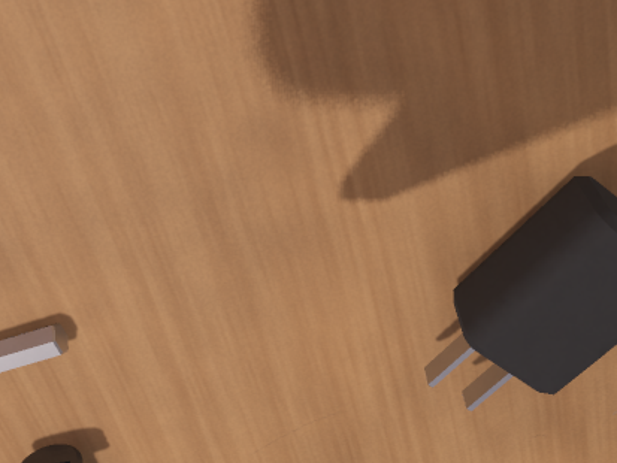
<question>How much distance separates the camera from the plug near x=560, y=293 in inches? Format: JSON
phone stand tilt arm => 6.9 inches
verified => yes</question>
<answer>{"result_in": 7.2}</answer>
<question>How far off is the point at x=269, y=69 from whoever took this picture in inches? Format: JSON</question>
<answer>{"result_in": 7.1}</answer>
